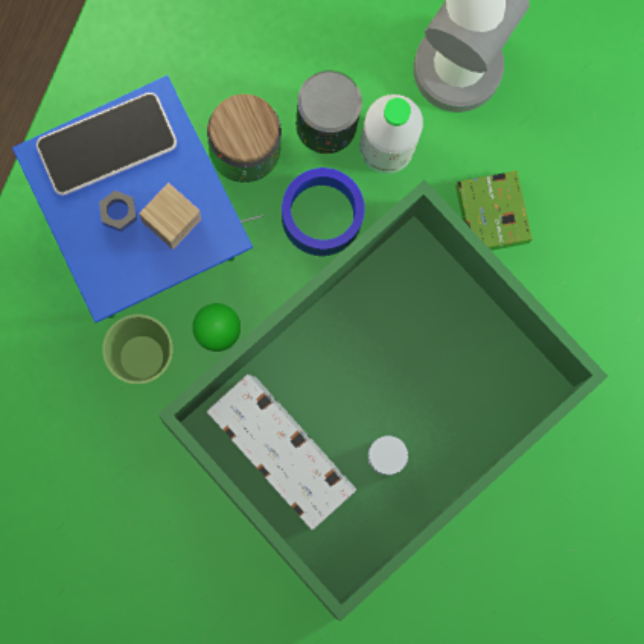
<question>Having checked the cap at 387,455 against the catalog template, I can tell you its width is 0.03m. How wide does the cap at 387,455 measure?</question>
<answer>0.03m wide.</answer>
